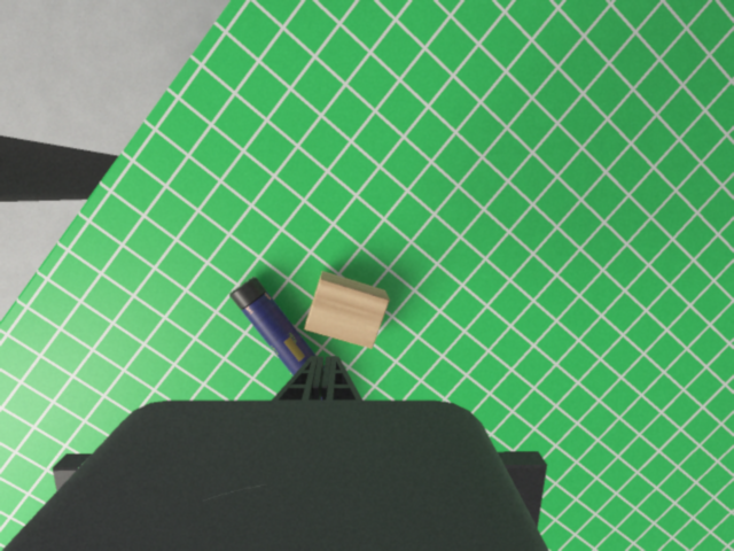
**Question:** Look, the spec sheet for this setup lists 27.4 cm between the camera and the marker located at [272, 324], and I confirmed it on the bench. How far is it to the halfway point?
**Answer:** 13.7 cm.

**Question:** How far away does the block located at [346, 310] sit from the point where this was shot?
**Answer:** 26.9 cm.

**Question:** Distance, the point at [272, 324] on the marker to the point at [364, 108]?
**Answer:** 15.8 cm.

